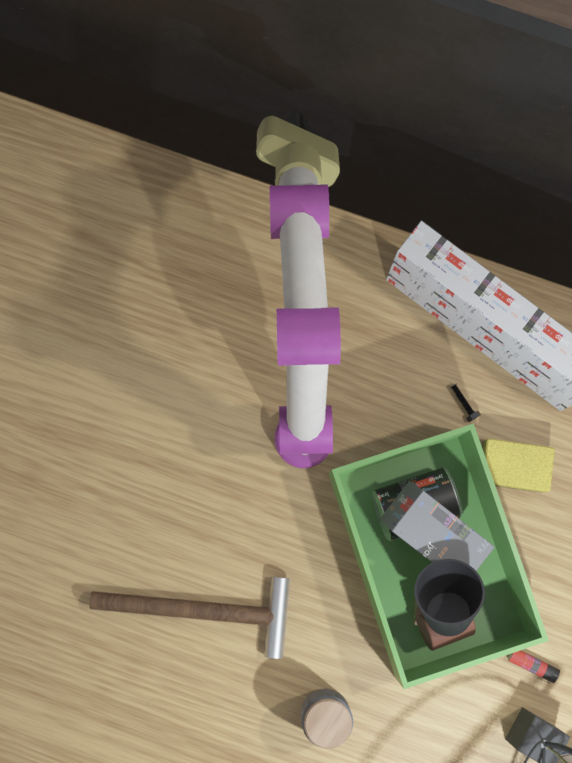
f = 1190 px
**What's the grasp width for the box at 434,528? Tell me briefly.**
I'd say 7 cm.

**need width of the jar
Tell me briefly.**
Just about 7 cm.

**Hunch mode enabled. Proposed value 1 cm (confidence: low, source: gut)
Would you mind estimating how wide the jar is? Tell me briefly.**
Maybe 7 cm.

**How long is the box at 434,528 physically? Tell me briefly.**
Probably 14 cm.

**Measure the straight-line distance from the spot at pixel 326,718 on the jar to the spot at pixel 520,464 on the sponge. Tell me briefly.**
The distance is about 44 cm.

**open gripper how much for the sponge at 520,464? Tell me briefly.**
About 9 cm across.

